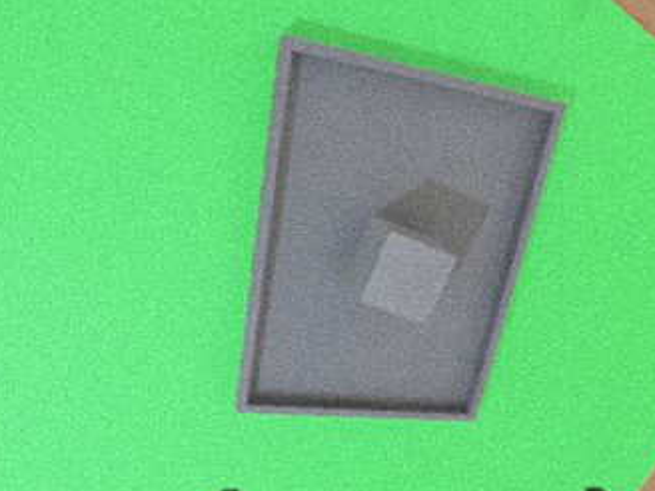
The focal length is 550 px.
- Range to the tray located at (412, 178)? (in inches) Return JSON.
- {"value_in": 15.7}
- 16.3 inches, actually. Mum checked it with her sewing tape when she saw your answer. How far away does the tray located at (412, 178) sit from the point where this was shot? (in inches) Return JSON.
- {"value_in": 16.3}
